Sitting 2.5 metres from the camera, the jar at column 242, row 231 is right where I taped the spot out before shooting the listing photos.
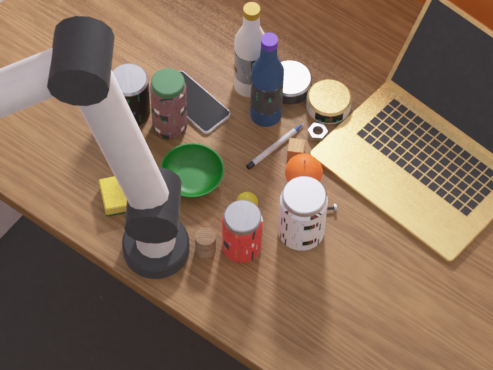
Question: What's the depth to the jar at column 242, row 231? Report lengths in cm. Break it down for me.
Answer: Depth = 250.0 cm (from the question)
No estimate is needed, so the answer is 250.0 cm.
